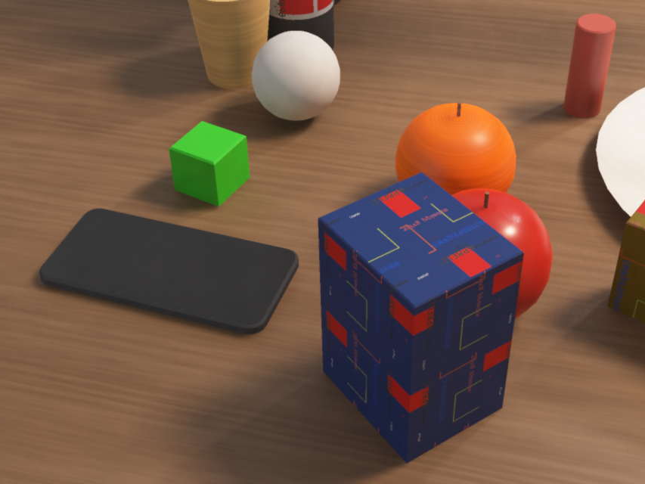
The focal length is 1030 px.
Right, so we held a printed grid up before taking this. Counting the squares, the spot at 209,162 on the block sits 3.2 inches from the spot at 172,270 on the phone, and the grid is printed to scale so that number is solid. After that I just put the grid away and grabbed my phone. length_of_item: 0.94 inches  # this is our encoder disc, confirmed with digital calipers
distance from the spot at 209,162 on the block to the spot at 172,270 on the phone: 3.2 inches
